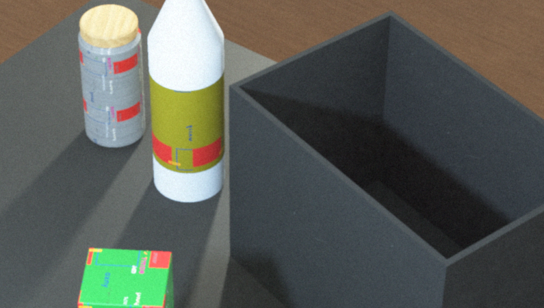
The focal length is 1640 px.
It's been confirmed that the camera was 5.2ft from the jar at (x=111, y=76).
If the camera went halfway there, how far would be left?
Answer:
2.6ft
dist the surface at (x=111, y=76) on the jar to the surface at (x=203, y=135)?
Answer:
0.4ft
